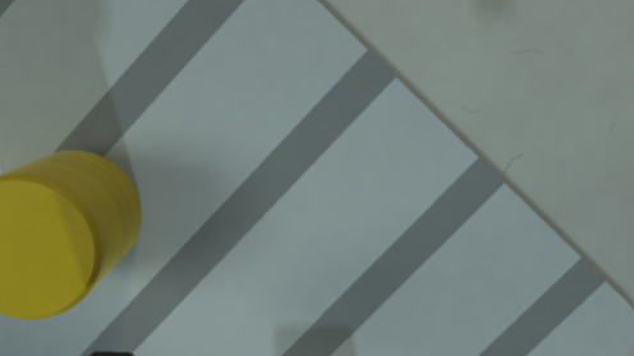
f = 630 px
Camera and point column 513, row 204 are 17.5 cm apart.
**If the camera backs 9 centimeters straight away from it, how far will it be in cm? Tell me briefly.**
It works out to 26.5 centimeters.

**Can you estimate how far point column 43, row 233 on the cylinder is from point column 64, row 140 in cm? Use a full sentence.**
From point column 43, row 233 on the cylinder to point column 64, row 140 it is 3.8 centimeters.

